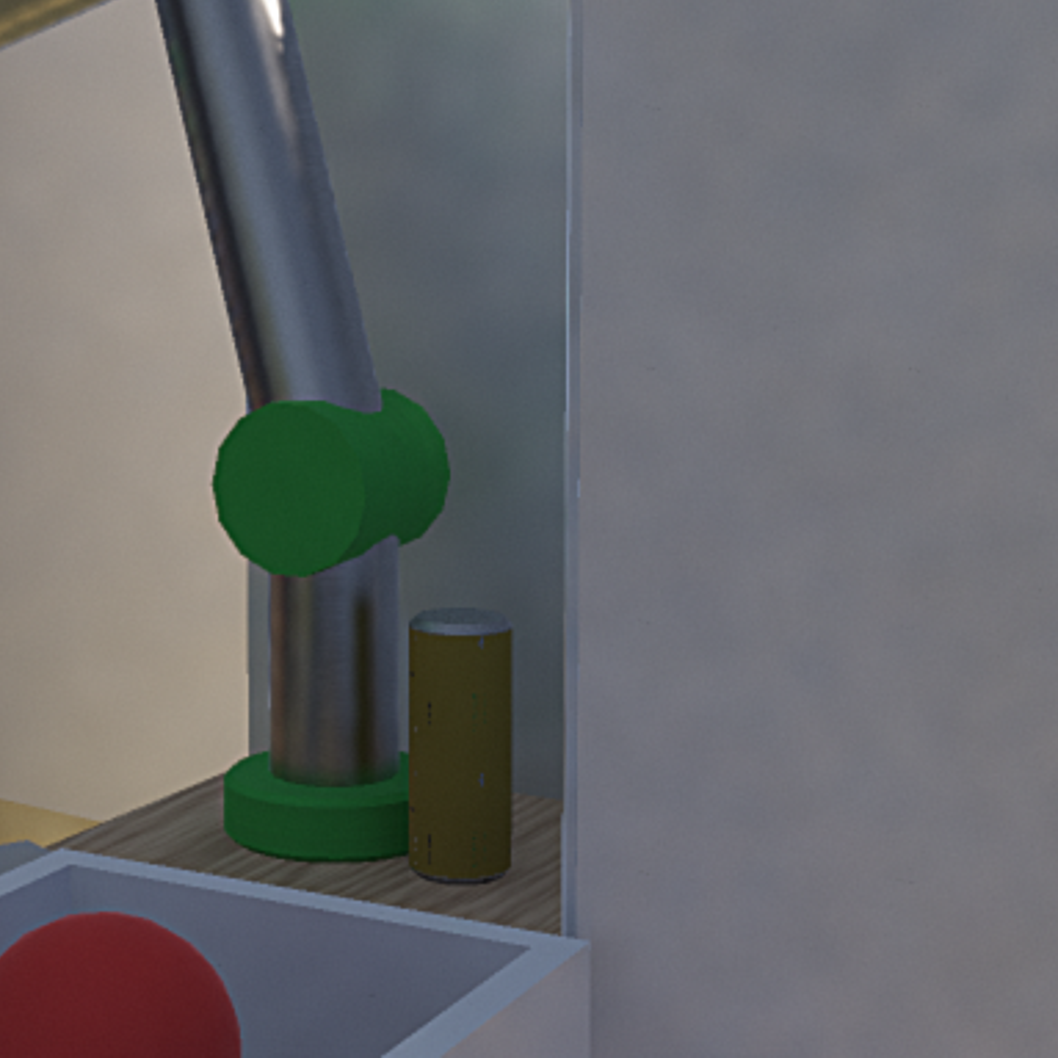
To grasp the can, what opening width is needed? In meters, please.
0.05

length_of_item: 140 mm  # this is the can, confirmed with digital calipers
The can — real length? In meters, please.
0.14

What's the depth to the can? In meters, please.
1.137

